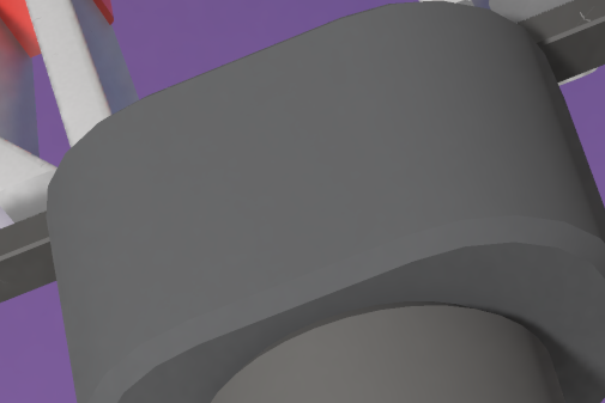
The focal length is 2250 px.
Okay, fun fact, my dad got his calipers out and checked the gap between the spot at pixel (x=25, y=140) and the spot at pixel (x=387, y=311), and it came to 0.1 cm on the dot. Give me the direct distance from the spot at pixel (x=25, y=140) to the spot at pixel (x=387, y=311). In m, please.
Roughly 0.101 m. The 0.1 cm figure must have the wrong number or unit.
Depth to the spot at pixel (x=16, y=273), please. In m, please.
0.349 m from the camera.
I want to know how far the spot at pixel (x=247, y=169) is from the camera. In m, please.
Roughly 0.306 m.
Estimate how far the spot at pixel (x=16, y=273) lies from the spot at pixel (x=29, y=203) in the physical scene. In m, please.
About 0.011 m, straight-line.
